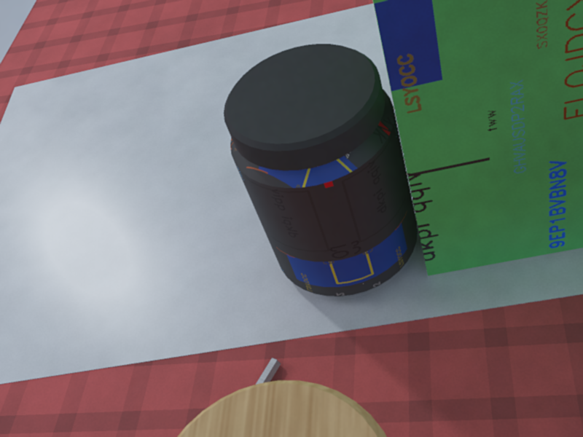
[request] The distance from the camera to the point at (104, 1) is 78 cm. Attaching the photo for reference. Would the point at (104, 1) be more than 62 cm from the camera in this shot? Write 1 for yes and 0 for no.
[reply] 1
